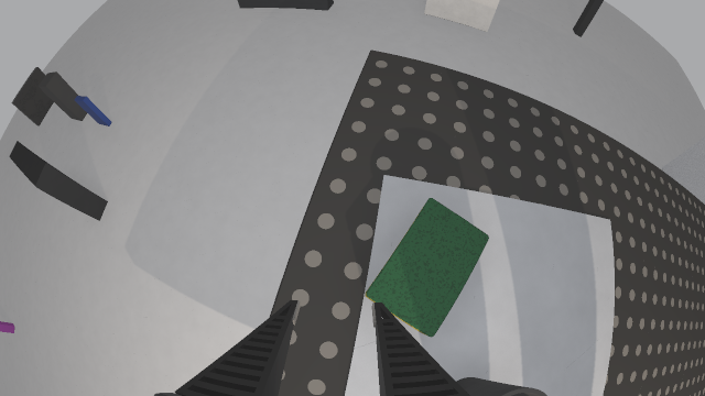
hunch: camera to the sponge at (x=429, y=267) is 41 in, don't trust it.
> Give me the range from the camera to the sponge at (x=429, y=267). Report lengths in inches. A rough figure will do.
Roughly 8 in
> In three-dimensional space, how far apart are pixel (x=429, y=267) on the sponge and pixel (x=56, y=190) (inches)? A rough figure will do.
Roughly 49 in
